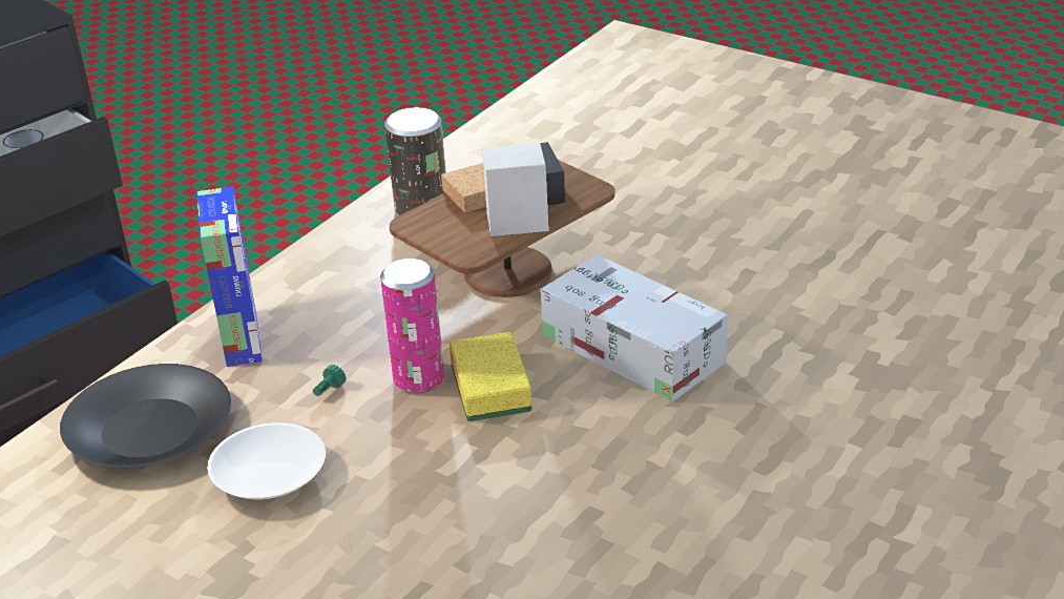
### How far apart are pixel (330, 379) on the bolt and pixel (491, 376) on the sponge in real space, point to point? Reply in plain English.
The distance is about 0.17m.

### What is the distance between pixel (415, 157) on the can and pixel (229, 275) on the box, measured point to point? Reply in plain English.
approx 0.32m

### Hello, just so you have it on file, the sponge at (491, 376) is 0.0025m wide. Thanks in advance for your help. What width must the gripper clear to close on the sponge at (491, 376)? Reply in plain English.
Roughly 0.07m. The 0.0025m figure must have the wrong number or unit.

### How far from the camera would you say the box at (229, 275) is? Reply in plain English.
I'd say 1.57m.

